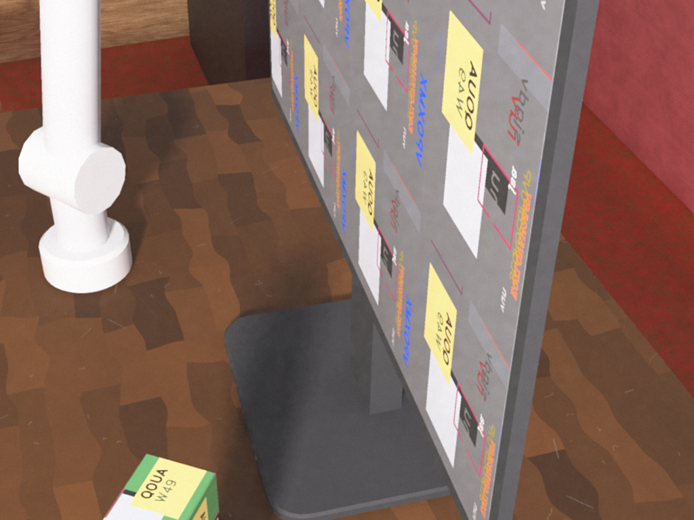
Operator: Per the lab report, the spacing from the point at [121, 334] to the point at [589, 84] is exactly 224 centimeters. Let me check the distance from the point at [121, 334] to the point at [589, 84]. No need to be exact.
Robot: 224 centimeters
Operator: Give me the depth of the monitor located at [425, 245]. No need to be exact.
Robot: approximately 57 centimeters
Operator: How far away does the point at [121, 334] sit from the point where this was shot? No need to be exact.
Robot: approximately 89 centimeters
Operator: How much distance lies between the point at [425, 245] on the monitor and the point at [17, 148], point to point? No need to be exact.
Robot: approximately 68 centimeters
